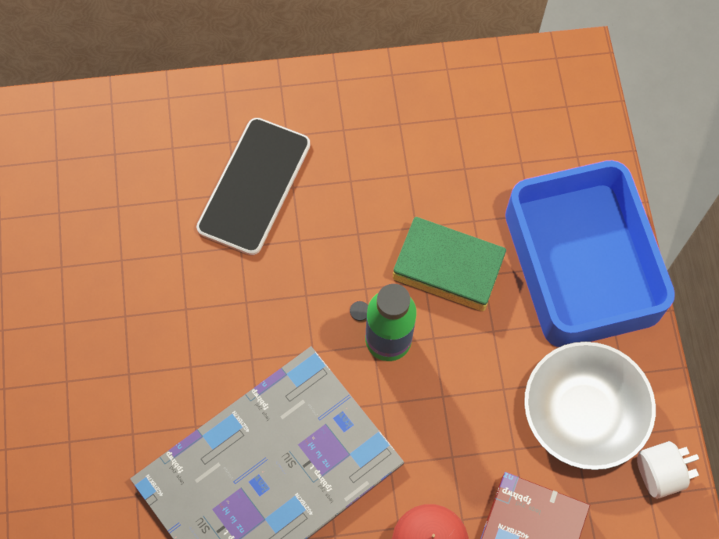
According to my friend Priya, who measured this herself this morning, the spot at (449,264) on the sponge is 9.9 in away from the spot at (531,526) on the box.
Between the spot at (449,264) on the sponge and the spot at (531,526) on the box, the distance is 9.9 in.
